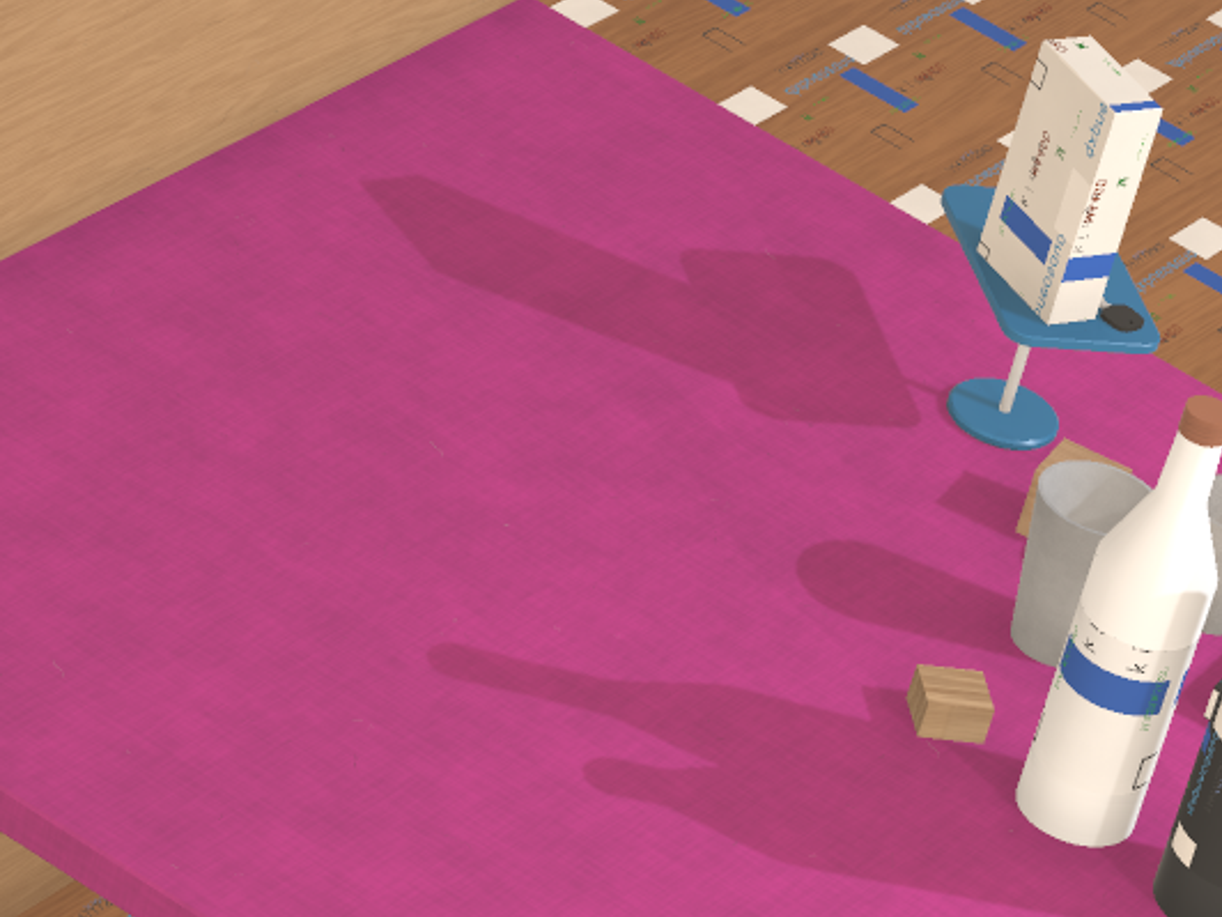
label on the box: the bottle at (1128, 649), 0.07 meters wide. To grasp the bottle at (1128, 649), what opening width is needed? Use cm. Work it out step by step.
Real size = 7.0 cm (as stated)
Answer: 7.0 cm
